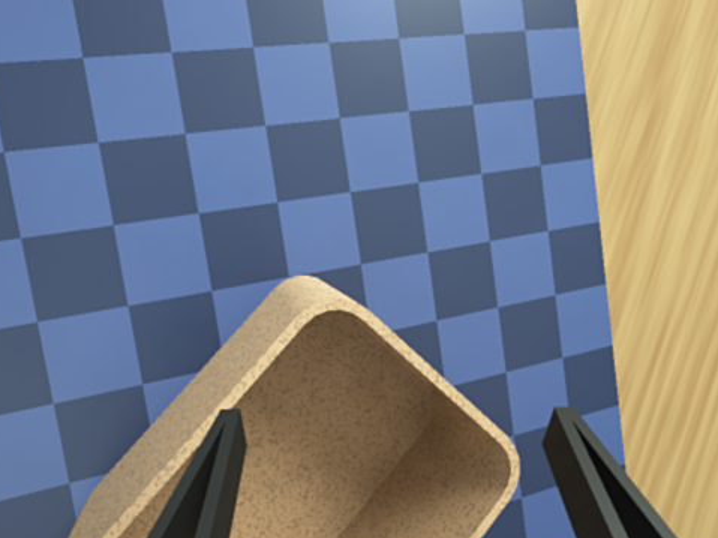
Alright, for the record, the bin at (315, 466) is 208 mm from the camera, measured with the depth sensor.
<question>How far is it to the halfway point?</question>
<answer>104 mm</answer>
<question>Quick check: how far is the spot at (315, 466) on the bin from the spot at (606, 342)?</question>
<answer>Roughly 154 mm</answer>
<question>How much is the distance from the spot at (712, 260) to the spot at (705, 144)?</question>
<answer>Roughly 61 mm</answer>
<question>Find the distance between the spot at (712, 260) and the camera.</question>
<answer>Roughly 261 mm</answer>
